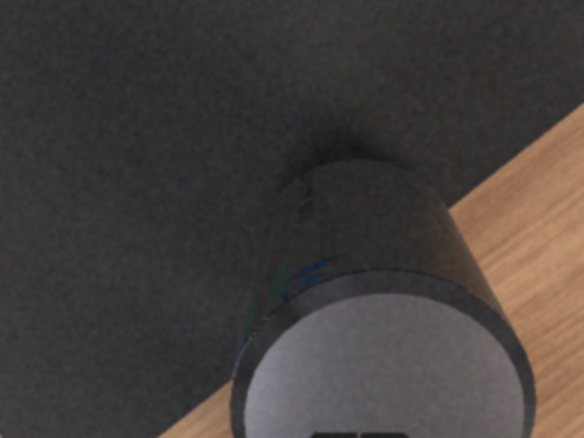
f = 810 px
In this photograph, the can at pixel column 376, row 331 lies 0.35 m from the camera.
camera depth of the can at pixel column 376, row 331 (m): 0.35
